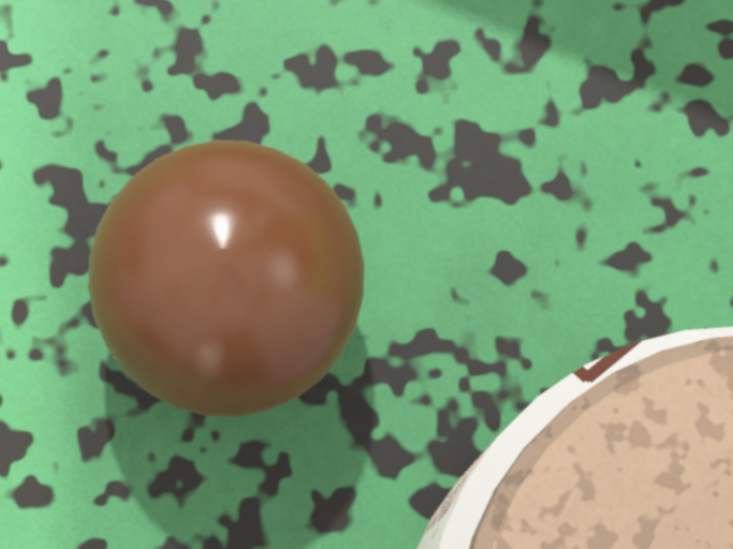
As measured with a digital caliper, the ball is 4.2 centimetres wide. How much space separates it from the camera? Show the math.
Actual size: about 4.2 cm (your figure)
Opposite edges: (88, 278), (363, 278)
Size in the image = 363 - 88 = 275 px
Focal length: about 2540 px
Distance from the camera = focal length * actual size / size in the image = 2540 * 4.2 / 275 = 38.8 cm
